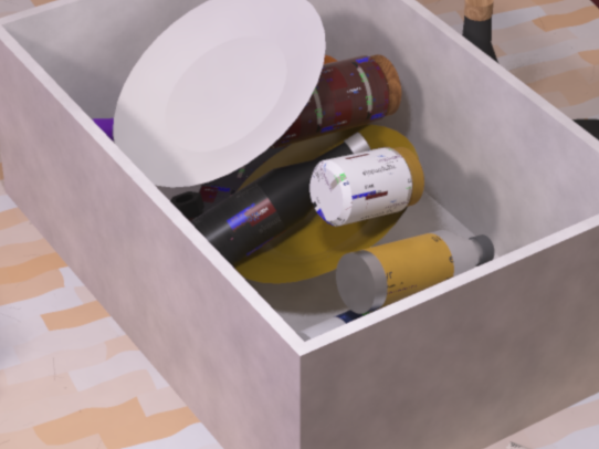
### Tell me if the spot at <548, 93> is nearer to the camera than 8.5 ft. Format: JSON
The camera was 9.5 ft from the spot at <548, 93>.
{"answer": false}

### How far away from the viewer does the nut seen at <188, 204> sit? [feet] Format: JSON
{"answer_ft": 8.5}

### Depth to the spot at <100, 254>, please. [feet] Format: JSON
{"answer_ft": 8}

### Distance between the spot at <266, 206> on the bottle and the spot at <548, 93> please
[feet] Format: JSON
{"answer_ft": 2.2}

